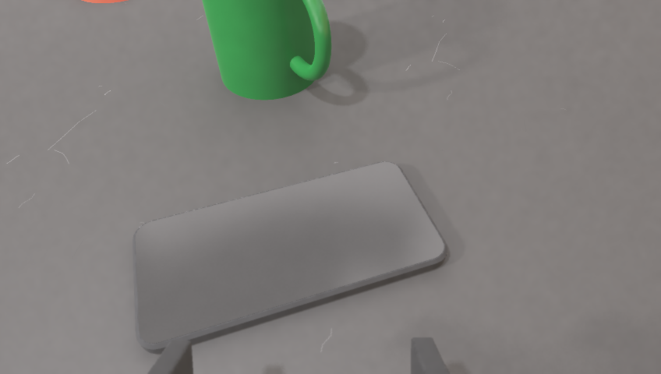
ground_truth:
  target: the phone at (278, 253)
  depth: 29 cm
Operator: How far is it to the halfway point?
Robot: 14.5 cm.
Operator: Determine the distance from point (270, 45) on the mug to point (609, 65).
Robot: 32.7 cm.
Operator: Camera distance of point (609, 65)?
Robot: 43.5 cm.
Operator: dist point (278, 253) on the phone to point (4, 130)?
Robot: 29.3 cm.
